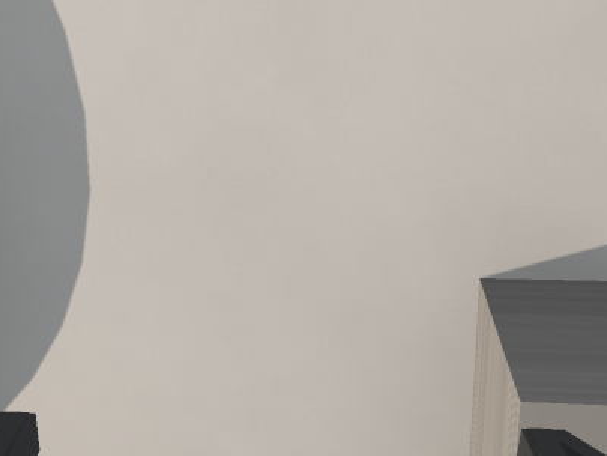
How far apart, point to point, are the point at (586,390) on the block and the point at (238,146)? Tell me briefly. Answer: Straight line: 77 mm.
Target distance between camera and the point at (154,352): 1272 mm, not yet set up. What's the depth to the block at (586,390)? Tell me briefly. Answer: Approximately 113 mm.
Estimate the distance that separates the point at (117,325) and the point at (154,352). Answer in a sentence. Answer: The distance is about 10 mm.
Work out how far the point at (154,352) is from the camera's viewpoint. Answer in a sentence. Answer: The depth is 164 mm.
